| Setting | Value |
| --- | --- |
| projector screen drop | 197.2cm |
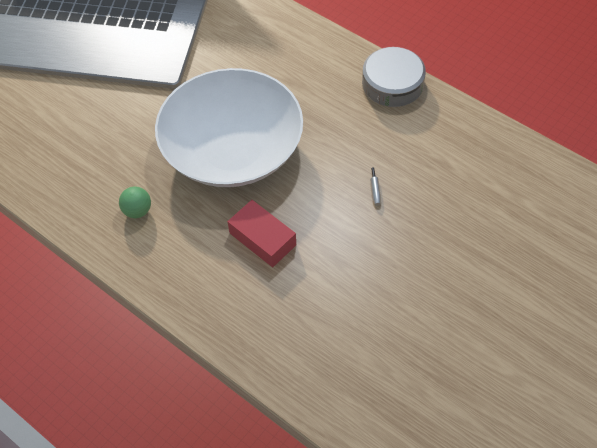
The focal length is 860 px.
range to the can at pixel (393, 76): 115.5cm
